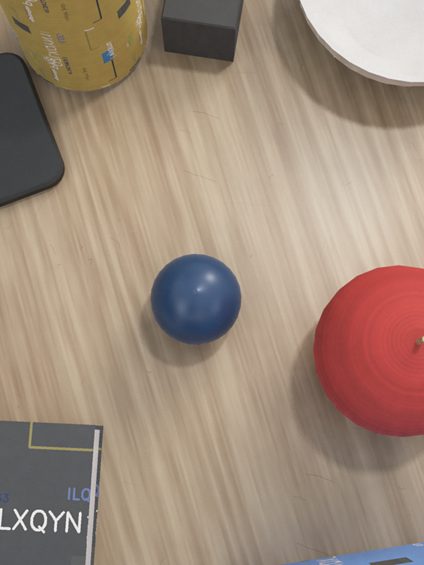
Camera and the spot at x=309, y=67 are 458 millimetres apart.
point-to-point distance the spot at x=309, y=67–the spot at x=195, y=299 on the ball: 157 millimetres
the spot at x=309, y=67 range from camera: 458 millimetres
